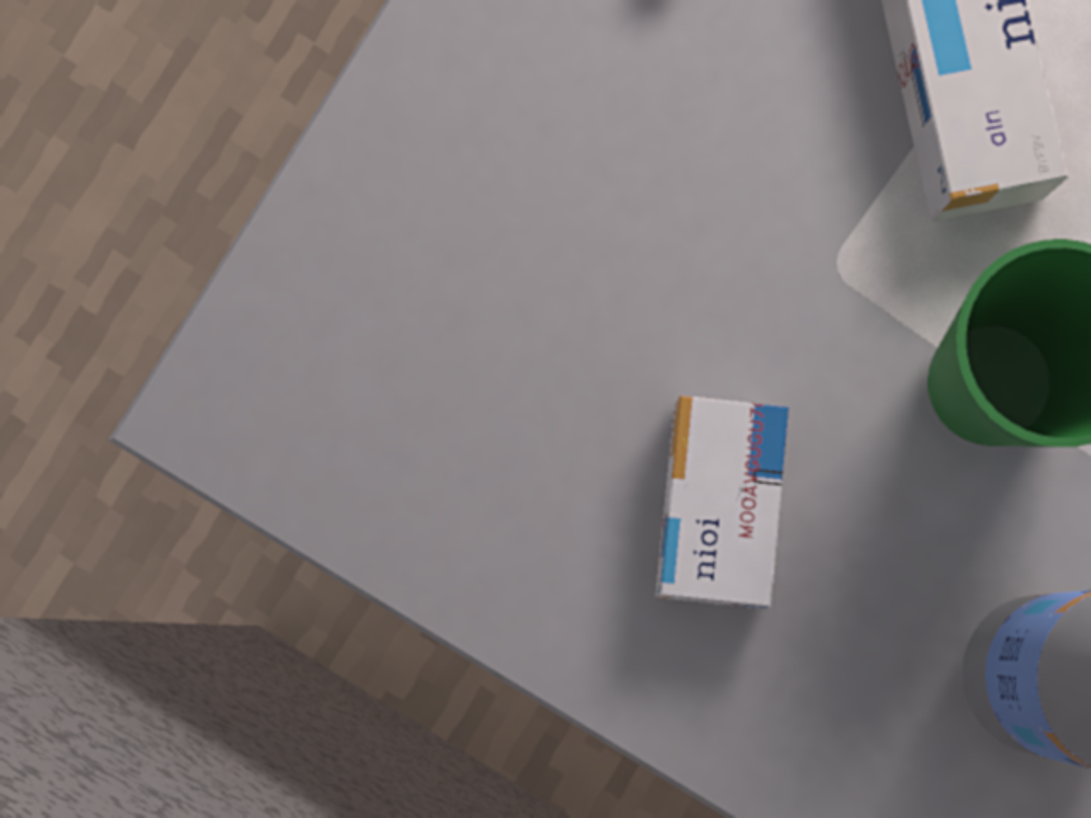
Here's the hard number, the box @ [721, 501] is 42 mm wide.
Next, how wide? 42 mm
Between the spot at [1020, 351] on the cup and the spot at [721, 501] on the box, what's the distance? 135 mm
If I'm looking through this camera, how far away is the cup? 759 mm
